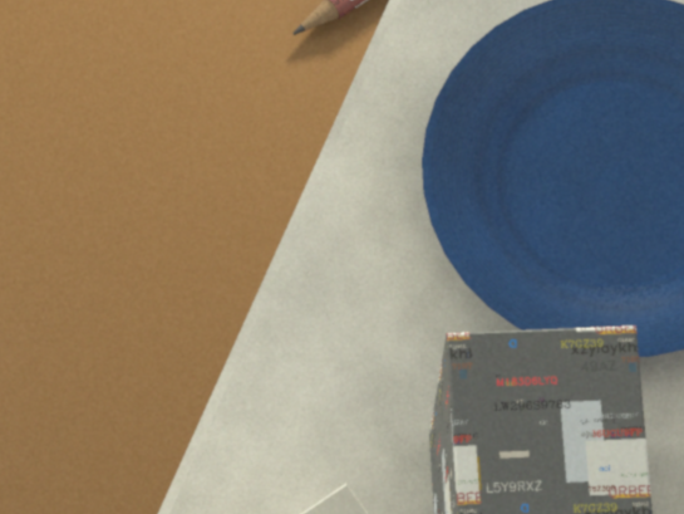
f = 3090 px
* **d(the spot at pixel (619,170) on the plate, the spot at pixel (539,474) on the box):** 20.1 cm
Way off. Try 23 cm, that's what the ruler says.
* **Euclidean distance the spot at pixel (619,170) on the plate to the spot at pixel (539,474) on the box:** 23 cm
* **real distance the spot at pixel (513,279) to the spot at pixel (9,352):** 49.4 cm
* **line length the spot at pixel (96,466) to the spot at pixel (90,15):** 27.7 cm
